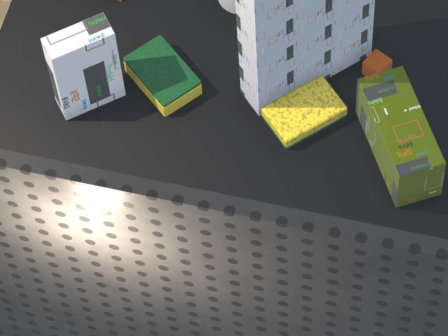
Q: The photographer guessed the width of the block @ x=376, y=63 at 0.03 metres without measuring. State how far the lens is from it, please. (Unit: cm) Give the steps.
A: True span ≈ 4.1 cm
Edge pixels: (362, 64), (388, 57)
Span in the image = sqrt((388 - 362)^2 + (64 - 57)^2) = 27 px
Focal length ≈ 1600 px
Depth = focal length * true span / span in the image = 1600 * 4.1 / 27 = 243.0 cm
